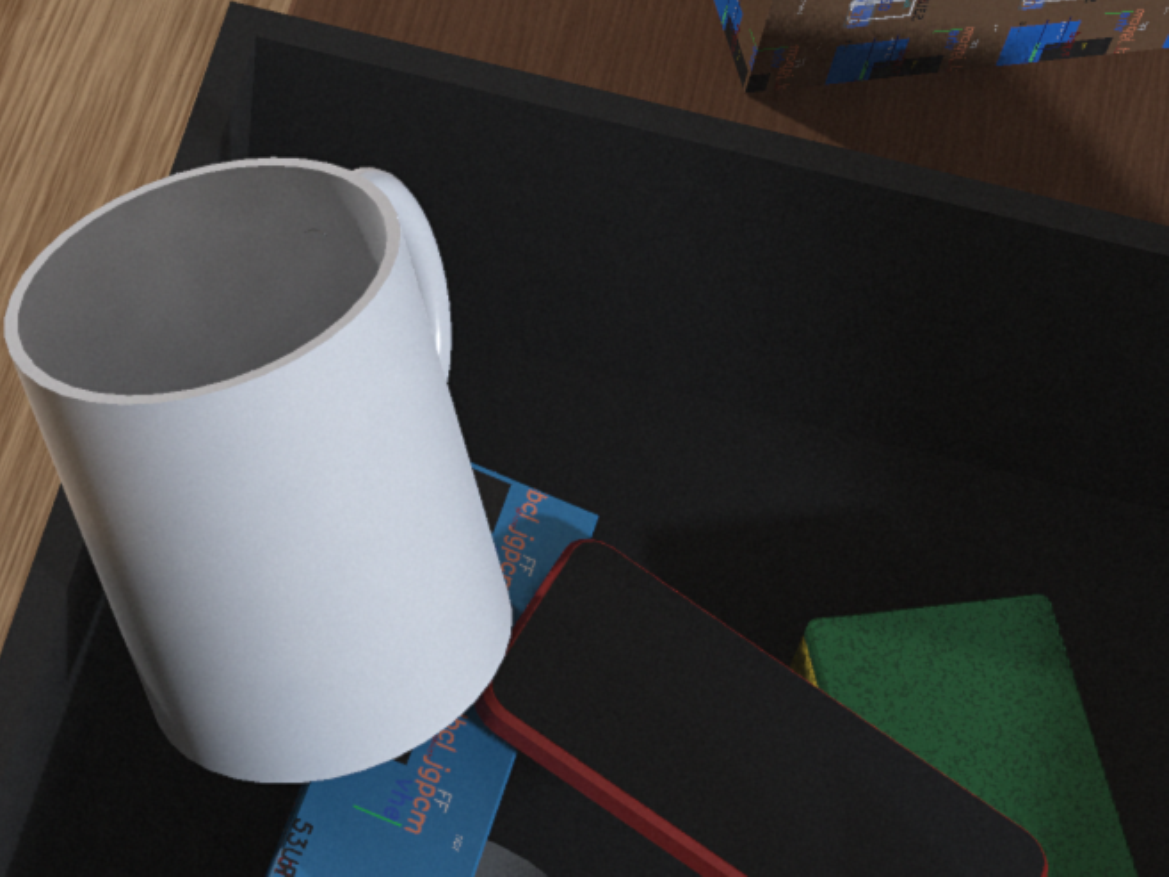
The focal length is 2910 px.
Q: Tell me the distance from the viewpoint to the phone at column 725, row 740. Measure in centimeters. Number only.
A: 70.4
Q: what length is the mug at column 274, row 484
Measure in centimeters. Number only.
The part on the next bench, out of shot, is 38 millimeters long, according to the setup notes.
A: 14.2
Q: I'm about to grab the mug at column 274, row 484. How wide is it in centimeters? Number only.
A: 8.7
